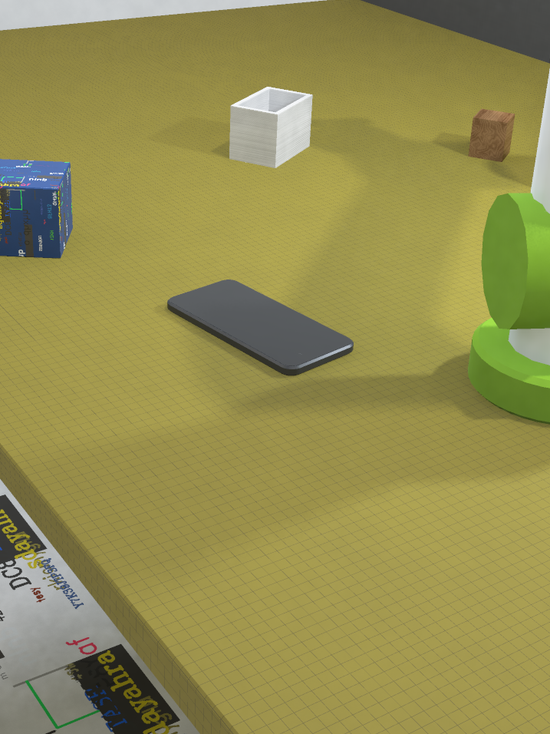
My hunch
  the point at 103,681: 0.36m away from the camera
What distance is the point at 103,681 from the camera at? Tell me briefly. The point at 103,681 sits 1.46m from the camera.
